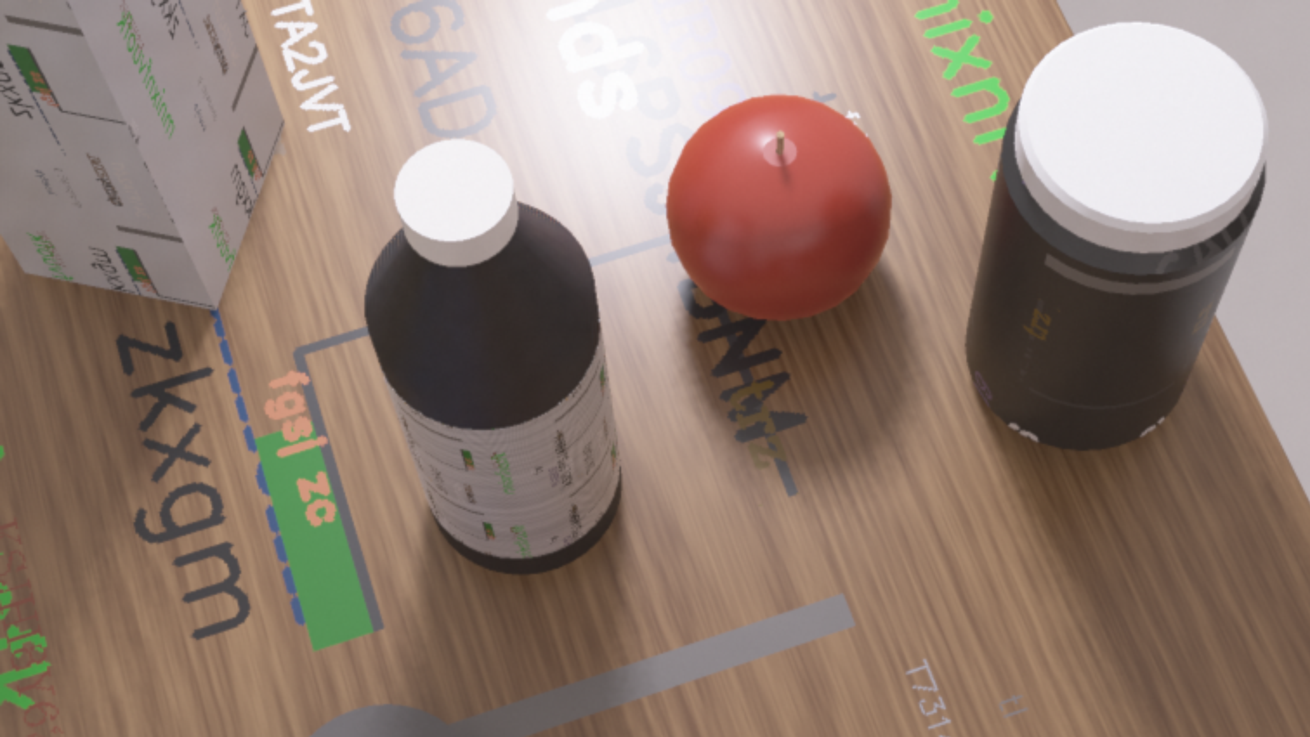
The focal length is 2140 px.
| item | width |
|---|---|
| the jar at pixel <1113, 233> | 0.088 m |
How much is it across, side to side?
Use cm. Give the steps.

Actual size: about 8.8 cm (from the question)
So the width is 8.8 cm.
